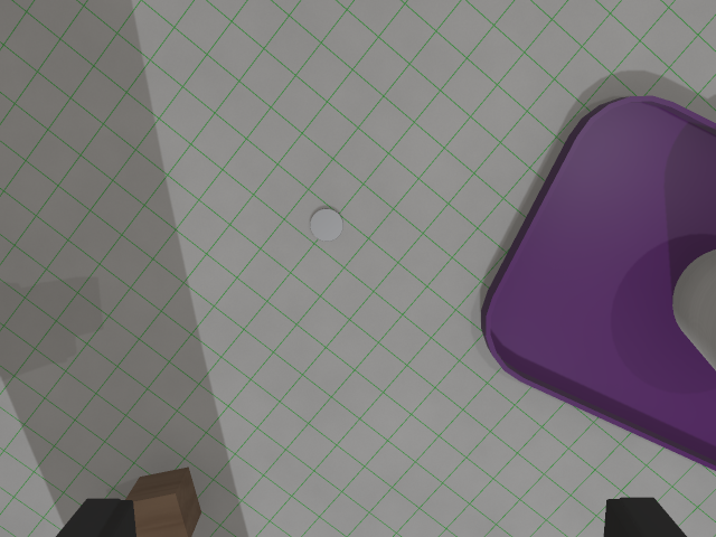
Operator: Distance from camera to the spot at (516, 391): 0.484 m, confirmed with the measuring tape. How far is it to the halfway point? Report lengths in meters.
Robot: Going by the figure you gave, it's 0.242 m.
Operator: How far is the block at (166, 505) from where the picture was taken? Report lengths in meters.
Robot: The distance from the camera to the block at (166, 505) is 0.462 m.
